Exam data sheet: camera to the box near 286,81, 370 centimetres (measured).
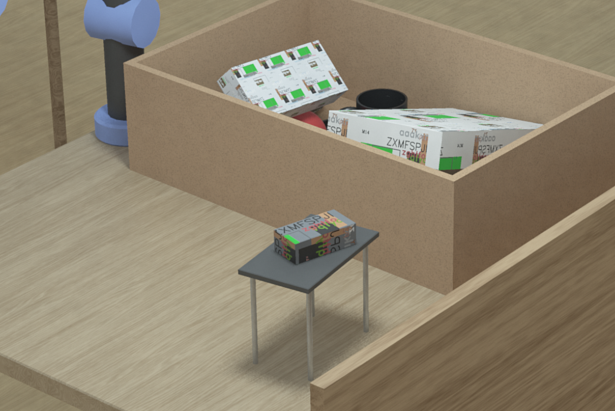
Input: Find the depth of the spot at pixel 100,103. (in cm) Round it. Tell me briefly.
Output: It's 592 centimetres away.
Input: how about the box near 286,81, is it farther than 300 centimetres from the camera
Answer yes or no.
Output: Yes
